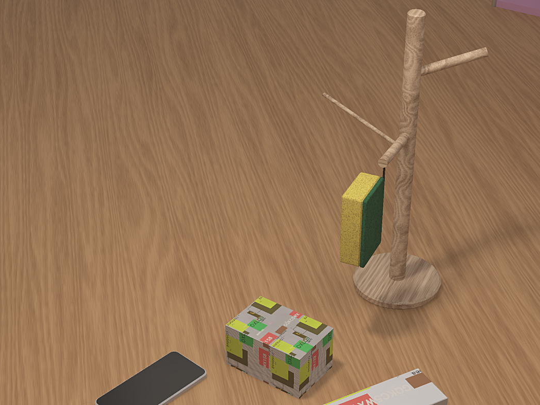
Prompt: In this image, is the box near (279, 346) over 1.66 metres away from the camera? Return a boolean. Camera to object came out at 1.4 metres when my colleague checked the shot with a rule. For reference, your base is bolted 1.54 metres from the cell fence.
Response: false

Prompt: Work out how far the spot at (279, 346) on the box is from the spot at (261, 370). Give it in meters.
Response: 0.06 metres

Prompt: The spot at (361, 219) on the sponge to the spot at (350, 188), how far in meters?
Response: 0.04 metres

